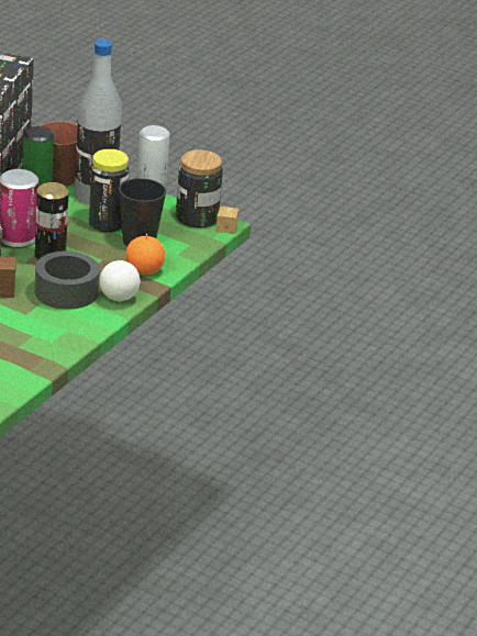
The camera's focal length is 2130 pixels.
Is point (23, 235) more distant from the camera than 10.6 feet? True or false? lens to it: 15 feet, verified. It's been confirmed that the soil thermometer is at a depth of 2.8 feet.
true
